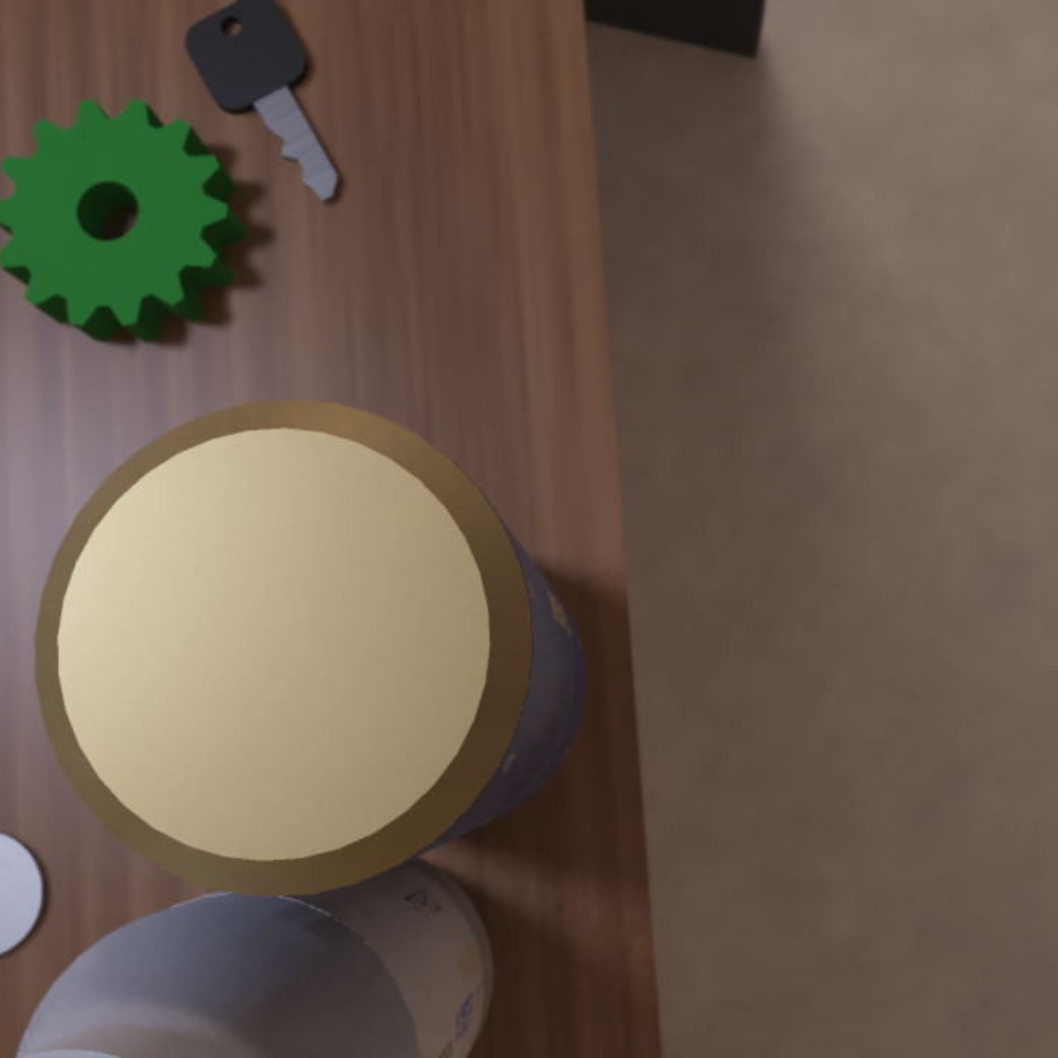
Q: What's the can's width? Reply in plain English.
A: The can measures 2.1 inches across.
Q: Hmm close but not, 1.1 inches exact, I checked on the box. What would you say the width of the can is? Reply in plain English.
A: For the can, the width is 1.1 inches.
